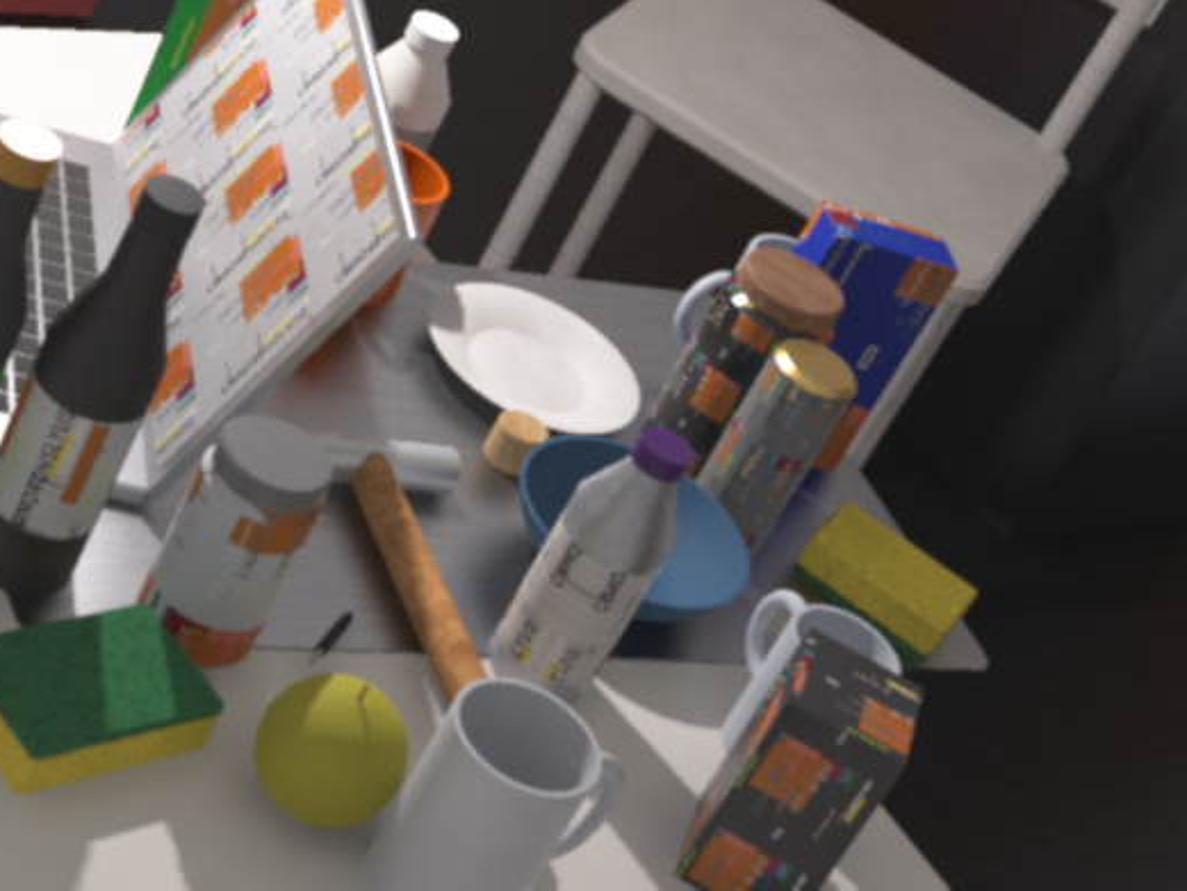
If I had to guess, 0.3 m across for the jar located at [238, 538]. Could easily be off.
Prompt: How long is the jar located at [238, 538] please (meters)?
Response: Around 0.12 m.

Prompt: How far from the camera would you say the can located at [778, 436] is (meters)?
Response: Around 1.64 m.

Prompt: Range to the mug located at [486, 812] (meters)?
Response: Around 1.28 m.

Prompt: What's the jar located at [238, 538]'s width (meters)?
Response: Around 0.06 m.

